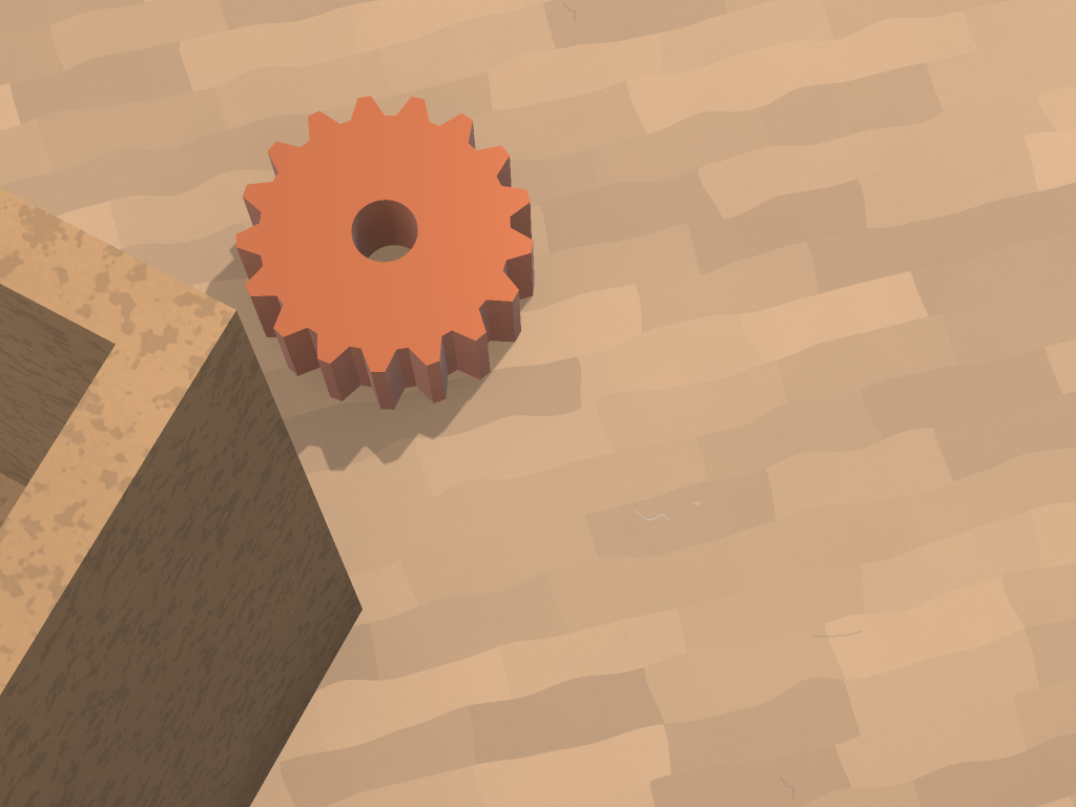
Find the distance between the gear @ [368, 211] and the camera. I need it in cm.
42.2
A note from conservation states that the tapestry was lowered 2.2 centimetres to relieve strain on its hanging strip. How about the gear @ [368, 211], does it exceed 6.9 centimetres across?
No
